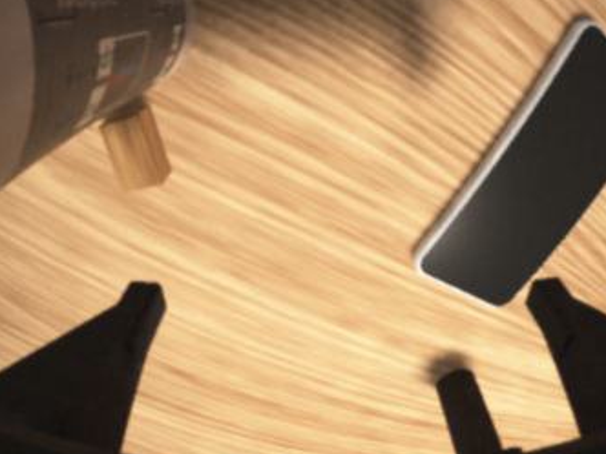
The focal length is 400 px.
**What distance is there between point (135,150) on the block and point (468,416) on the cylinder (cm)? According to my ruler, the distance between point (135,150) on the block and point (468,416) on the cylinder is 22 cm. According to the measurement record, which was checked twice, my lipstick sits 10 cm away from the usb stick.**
22 centimetres

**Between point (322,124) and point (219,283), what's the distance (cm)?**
Around 9.3 centimetres

